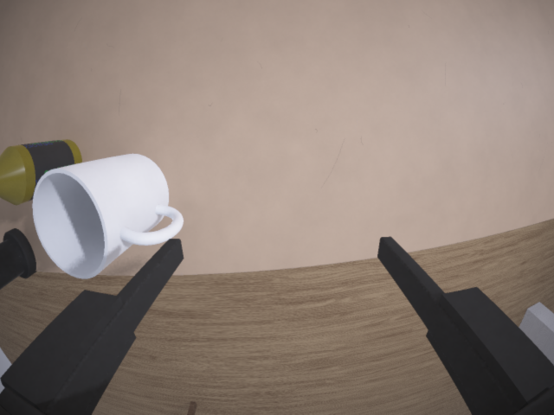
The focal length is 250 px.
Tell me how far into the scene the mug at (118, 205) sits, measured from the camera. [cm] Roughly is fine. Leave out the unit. 16
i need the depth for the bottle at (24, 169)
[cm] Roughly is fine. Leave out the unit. 15
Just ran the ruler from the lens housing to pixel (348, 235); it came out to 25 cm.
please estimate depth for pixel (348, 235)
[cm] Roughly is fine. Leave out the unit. 25
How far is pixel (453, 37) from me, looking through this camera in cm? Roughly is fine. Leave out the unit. 19
